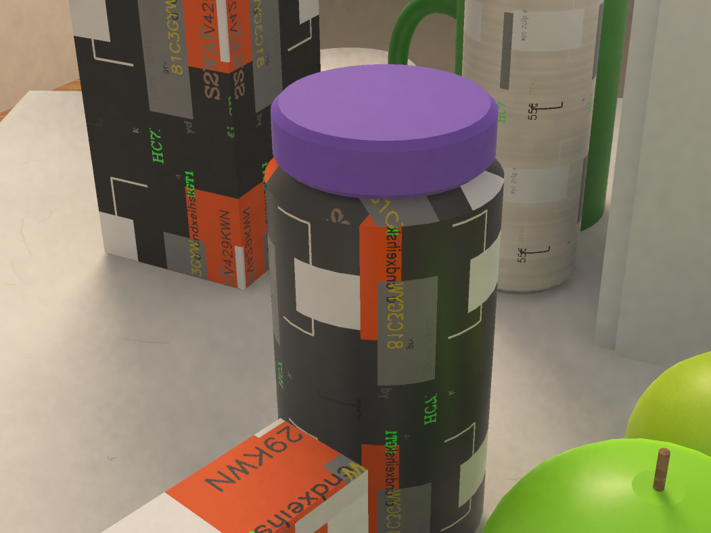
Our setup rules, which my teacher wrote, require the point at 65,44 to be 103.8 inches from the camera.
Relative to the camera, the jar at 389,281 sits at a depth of 10.2 inches.
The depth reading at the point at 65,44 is 126.7 inches.
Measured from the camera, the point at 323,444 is 9.8 inches away.
